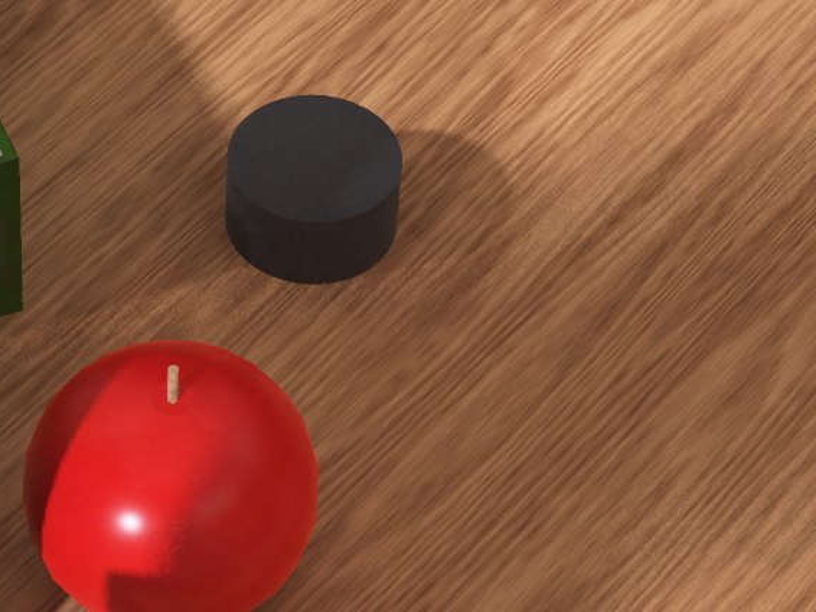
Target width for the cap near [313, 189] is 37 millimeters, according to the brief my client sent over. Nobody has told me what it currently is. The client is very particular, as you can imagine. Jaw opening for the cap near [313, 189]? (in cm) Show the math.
Distance from the camera: about 99.1 cm
Opposite edges: (227, 186), (399, 192)
Span in the image = sqrt((399 - 227)^2 + (192 - 186)^2) = 172 px
Focal length: about 3980 px
True span = distance from the camera * span in the image / focal length = 99.1 * 172 / 3980 = 4.3 cm
